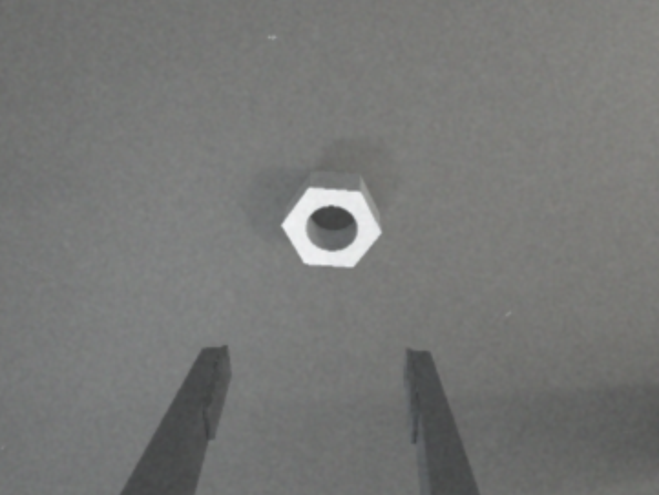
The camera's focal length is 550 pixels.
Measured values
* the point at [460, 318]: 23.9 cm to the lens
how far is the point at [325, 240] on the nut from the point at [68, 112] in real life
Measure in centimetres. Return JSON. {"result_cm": 10.3}
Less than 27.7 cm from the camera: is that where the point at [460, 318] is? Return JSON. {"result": true}
